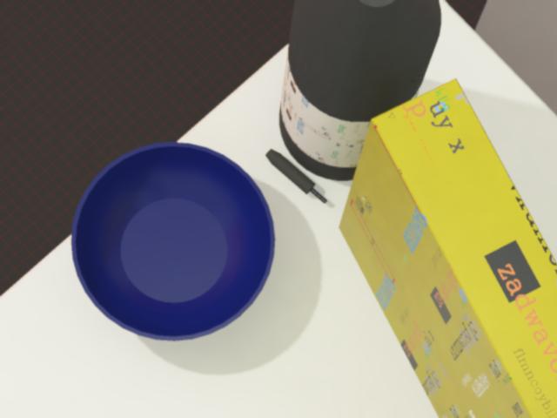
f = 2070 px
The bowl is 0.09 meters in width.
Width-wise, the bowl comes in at 0.09 meters.
